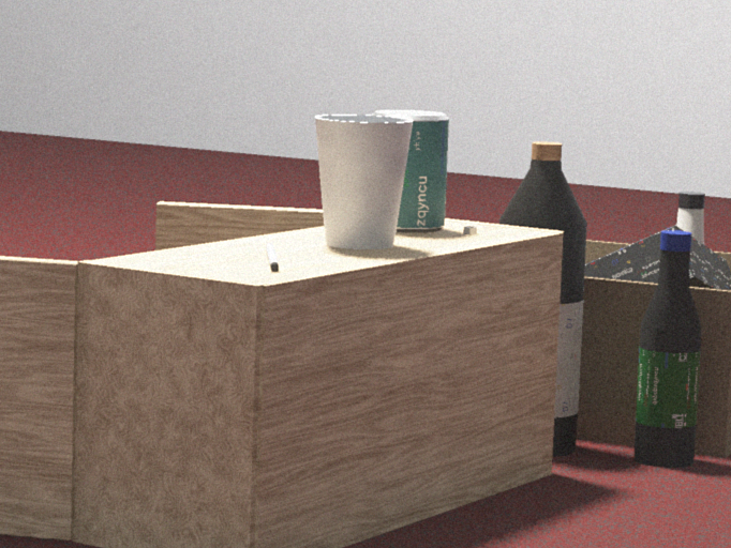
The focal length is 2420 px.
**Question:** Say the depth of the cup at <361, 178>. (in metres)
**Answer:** Roughly 2.12 metres from the viewpoint.

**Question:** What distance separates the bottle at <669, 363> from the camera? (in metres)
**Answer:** Approximately 2.37 metres.

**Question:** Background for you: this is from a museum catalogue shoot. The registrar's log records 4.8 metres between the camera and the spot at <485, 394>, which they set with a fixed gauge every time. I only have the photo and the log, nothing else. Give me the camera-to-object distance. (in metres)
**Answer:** That's 4.8 metres.

